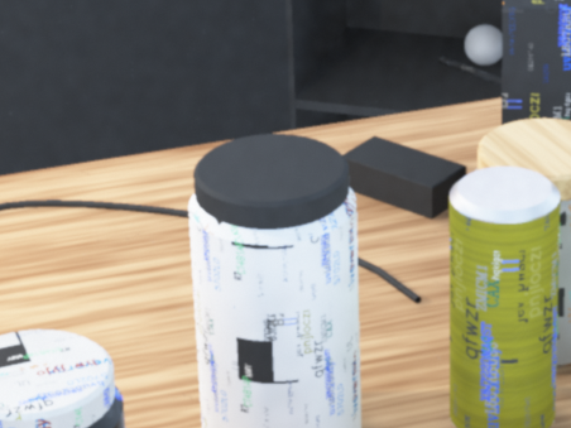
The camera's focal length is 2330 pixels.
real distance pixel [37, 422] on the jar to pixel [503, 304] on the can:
0.27 meters
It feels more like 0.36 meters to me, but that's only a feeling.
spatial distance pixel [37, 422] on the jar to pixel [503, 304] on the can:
0.27 meters
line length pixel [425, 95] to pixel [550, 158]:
1.06 meters
